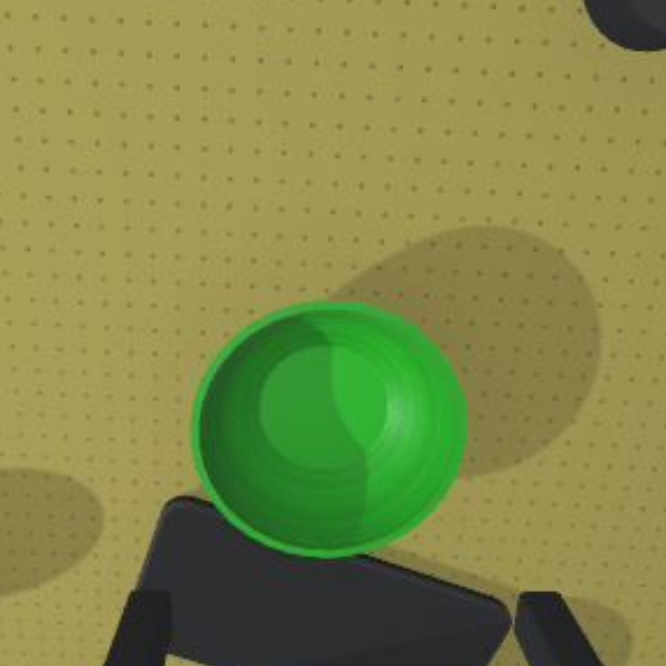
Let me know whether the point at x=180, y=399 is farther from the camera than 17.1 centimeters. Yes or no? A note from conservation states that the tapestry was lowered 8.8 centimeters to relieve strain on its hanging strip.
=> Yes
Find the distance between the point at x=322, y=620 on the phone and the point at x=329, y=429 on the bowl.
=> About 8.5 centimeters
